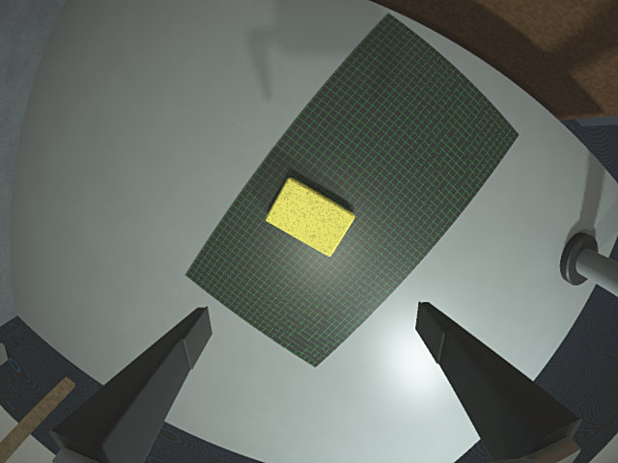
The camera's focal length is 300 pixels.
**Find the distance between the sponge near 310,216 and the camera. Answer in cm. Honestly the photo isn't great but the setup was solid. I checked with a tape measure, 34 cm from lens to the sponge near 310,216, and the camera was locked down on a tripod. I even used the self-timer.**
34 cm.

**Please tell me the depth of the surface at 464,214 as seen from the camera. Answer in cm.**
About 35.4 cm.

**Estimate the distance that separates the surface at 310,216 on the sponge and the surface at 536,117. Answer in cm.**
About 35.4 cm.

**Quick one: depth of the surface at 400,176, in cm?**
About 34.8 cm.

